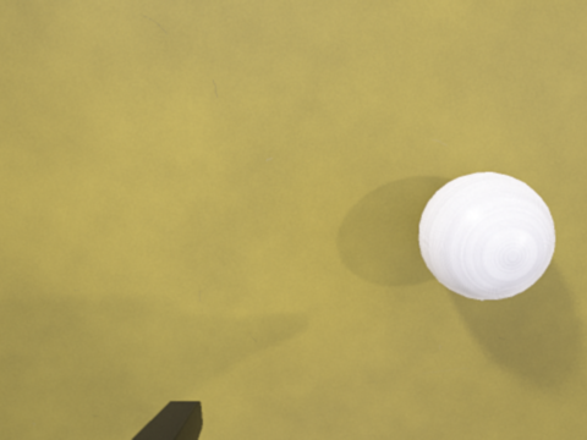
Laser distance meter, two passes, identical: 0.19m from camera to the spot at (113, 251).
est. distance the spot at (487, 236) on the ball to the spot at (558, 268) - 0.08m
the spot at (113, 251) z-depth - 0.19m
